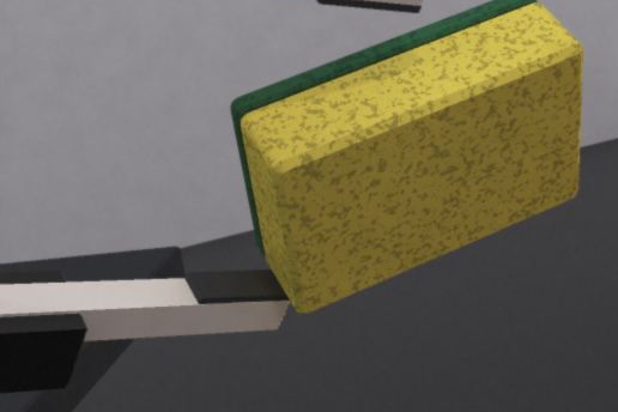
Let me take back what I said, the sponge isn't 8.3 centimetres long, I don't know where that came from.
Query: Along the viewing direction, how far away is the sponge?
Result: 36.9 centimetres
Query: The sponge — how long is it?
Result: 9.8 centimetres
